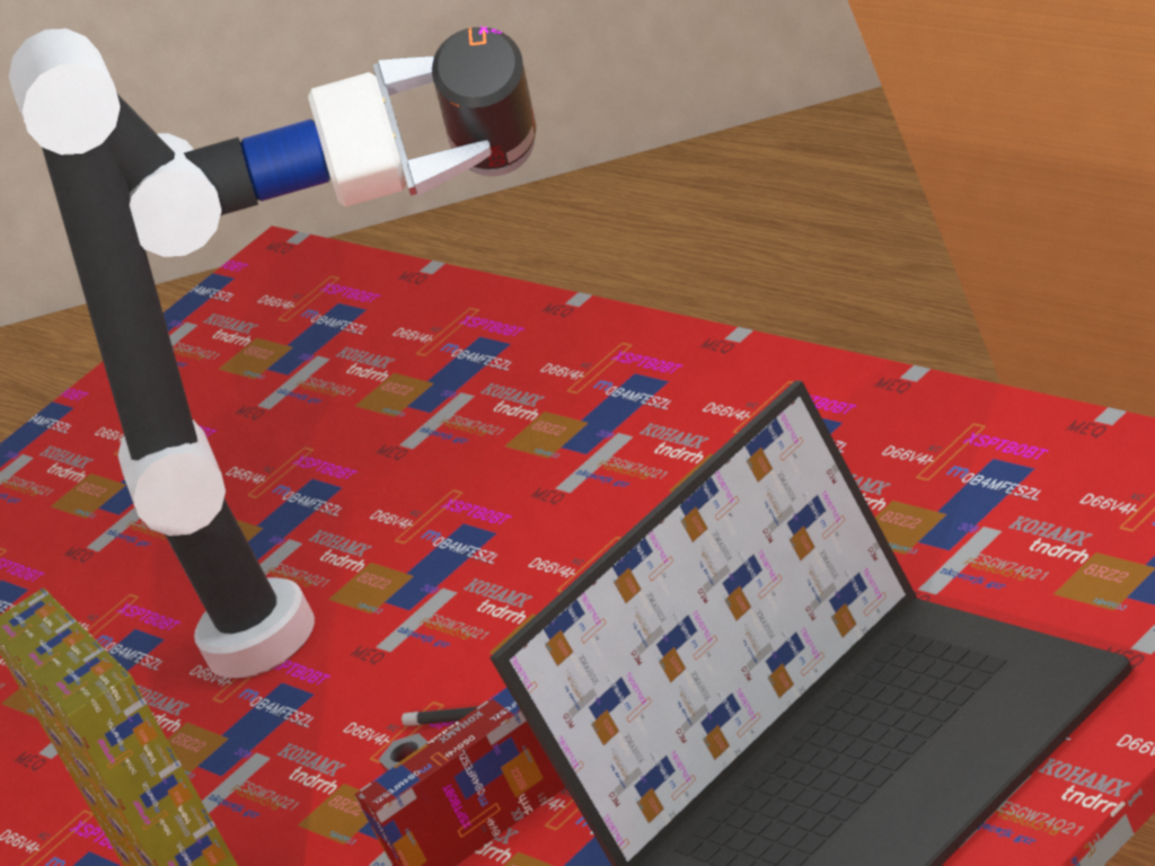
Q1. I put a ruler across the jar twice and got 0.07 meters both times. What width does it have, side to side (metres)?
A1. 0.07

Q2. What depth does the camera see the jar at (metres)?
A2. 3.03

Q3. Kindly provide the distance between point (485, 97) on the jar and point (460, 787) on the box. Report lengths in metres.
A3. 0.54

